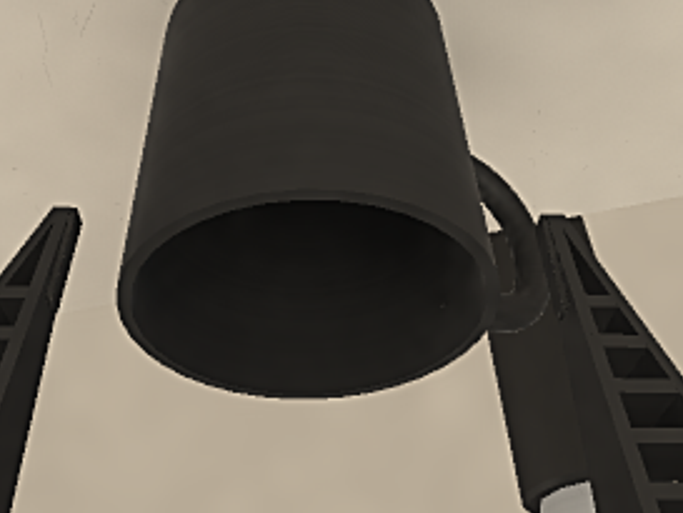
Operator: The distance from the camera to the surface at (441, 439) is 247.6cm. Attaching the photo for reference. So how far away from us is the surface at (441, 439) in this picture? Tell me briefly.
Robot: 247.6cm.
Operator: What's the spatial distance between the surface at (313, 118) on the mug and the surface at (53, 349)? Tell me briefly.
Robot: Straight line: 194.6cm.
